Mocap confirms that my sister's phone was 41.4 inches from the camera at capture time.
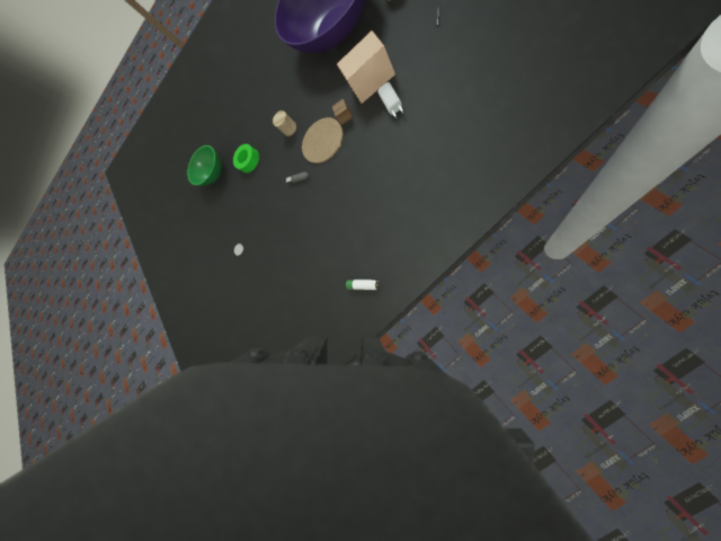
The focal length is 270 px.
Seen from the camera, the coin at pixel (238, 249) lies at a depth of 22.4 inches.
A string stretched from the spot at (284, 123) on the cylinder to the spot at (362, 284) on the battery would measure 14.1 inches.
